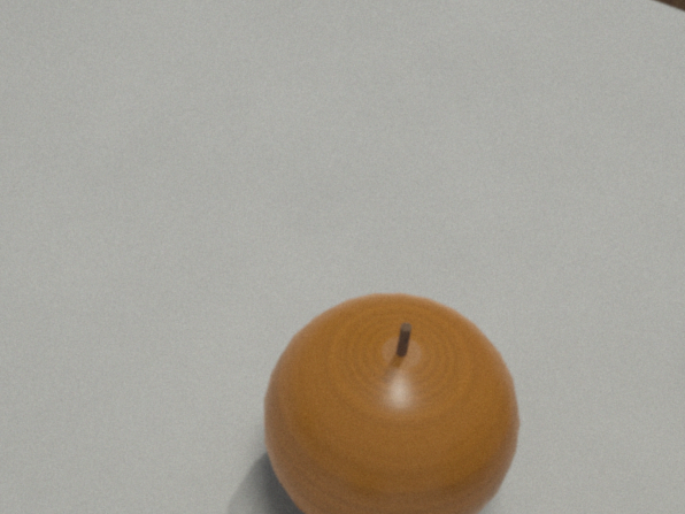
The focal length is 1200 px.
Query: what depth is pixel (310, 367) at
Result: approximately 28.1 centimetres
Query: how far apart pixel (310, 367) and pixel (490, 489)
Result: approximately 5.1 centimetres
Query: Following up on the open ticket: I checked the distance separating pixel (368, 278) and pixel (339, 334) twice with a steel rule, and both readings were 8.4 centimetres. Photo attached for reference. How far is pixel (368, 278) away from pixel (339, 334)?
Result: 8.4 centimetres
